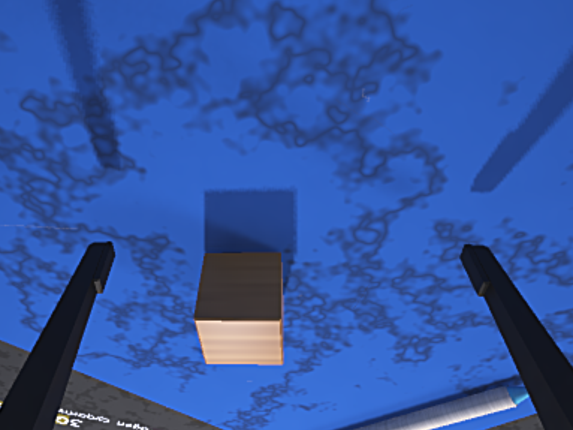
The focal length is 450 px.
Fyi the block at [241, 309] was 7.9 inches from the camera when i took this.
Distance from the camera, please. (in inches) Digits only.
7.9
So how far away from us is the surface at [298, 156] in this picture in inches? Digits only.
7.2
